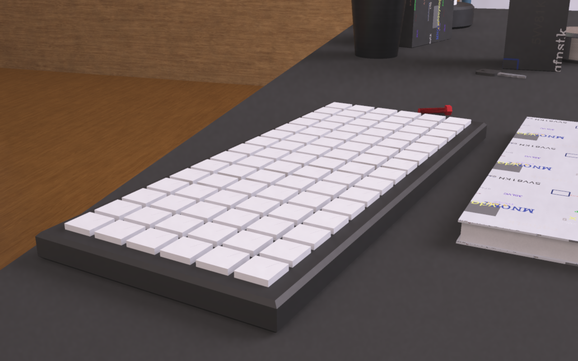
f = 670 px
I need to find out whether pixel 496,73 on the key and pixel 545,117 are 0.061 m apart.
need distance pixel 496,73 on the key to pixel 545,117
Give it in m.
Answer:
Close to 0.178 m.
